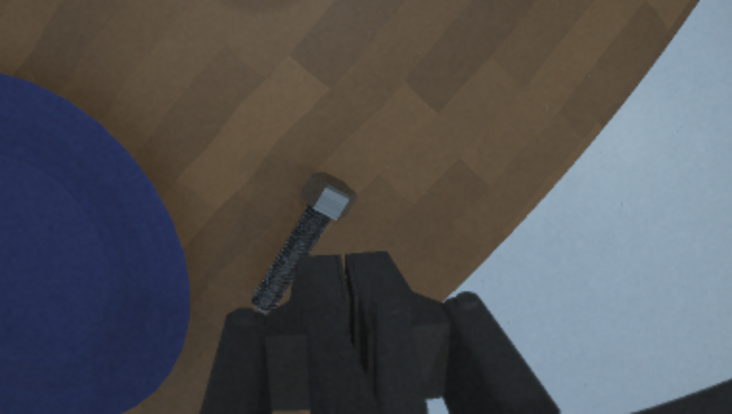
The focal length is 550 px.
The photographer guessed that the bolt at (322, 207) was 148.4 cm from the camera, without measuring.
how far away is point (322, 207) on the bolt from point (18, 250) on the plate 19.3 cm.
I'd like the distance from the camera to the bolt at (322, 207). 28.7 cm.
